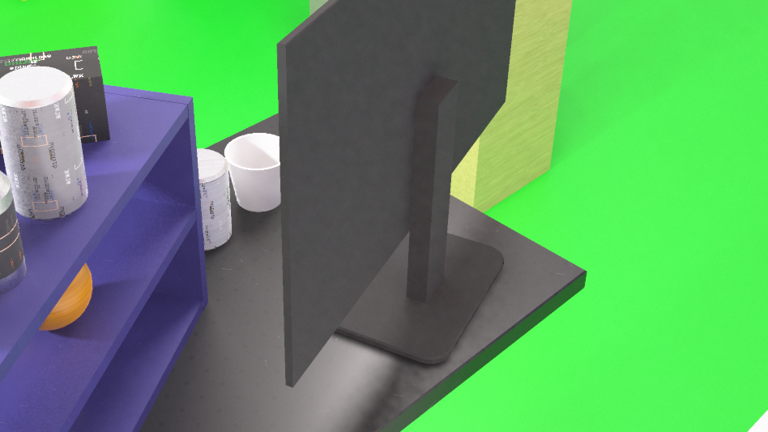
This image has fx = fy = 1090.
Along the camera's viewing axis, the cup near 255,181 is 139.6 centimetres out.
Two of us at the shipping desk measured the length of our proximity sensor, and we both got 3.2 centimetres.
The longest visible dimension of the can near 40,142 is 13.2 centimetres.
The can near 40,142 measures 6.4 centimetres across.
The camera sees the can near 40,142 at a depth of 90.7 centimetres.
